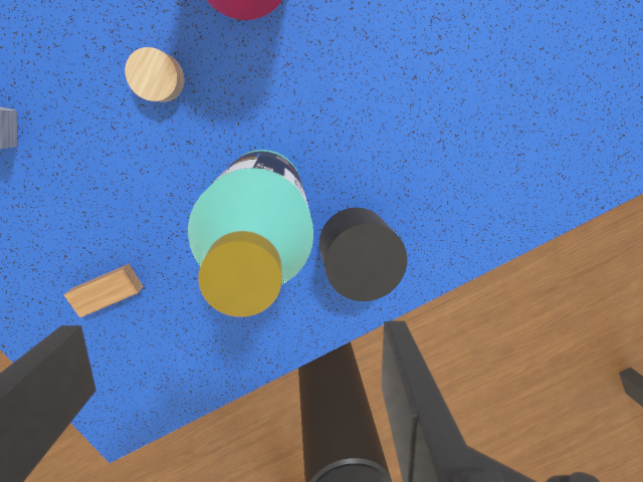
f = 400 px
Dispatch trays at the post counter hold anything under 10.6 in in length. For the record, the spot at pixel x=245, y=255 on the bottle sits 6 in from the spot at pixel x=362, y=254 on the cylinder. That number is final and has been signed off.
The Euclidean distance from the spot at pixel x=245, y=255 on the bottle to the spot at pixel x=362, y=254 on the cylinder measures 6 in.
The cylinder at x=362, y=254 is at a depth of 11 in.
